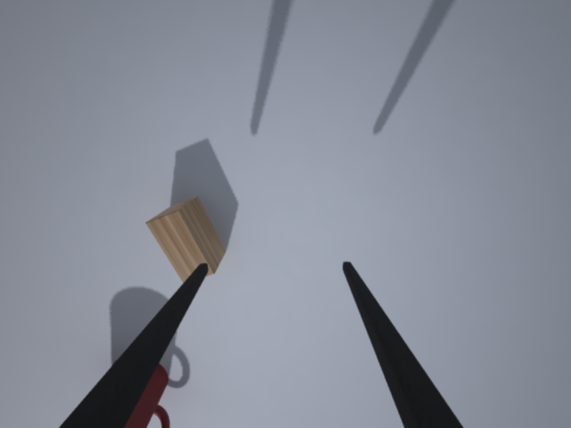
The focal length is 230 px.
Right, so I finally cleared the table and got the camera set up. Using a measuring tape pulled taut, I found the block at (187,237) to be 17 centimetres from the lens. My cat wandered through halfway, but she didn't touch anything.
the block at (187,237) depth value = 17 centimetres
